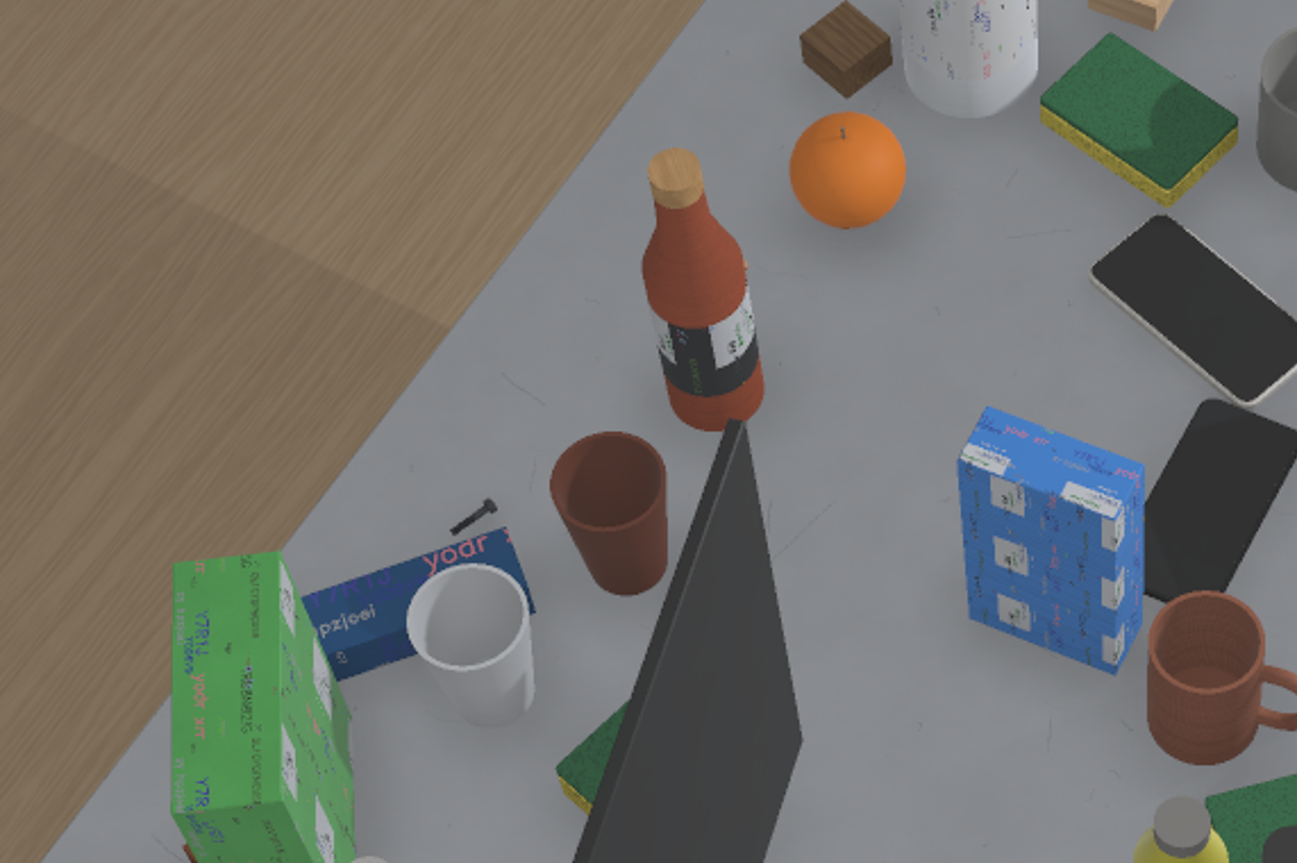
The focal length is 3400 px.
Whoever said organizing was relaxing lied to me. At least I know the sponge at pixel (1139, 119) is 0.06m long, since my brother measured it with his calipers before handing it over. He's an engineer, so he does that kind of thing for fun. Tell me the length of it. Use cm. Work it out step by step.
Physical size = 6.0 cm, as given
No estimate is needed, so the answer is 6.0 cm.
